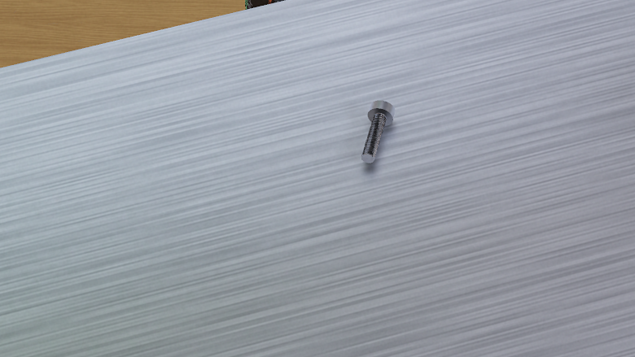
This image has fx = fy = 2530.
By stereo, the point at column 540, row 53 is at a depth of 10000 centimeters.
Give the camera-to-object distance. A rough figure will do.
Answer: 10000 centimeters can't be right. It looks like about 76 centimeters.
